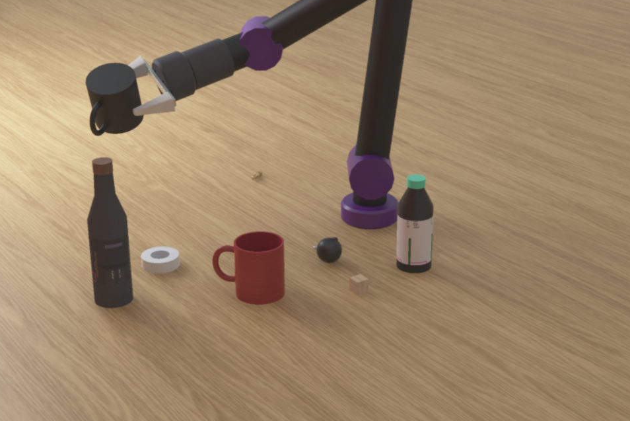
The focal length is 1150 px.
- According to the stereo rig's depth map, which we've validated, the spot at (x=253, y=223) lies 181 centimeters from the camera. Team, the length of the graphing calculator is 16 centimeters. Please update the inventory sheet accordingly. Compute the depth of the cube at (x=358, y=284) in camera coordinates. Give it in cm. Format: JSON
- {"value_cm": 158}
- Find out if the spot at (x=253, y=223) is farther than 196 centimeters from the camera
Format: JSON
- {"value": false}
